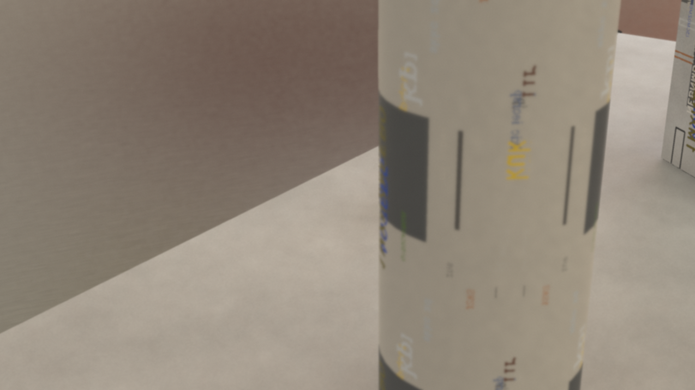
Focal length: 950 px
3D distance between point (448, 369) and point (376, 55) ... 93 inches
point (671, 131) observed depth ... 17.1 inches
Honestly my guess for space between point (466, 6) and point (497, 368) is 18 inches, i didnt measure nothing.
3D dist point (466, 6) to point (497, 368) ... 3.4 inches
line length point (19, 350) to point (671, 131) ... 11.6 inches
